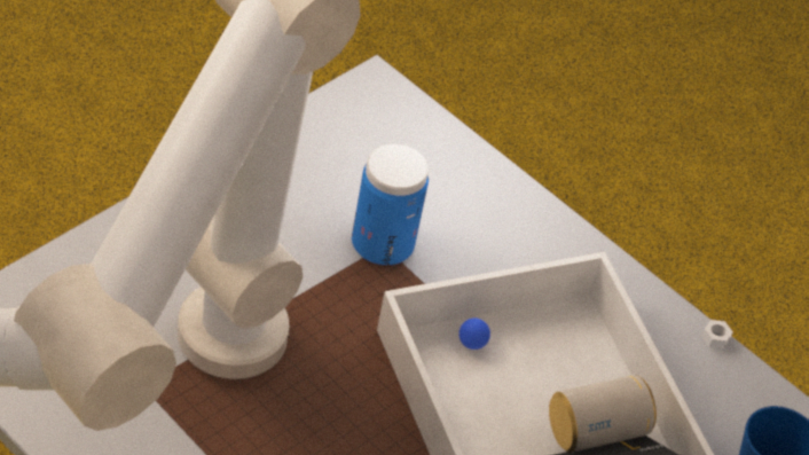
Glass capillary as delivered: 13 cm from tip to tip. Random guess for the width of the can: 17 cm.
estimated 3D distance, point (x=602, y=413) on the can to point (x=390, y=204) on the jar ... 38 cm.
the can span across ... 7 cm.
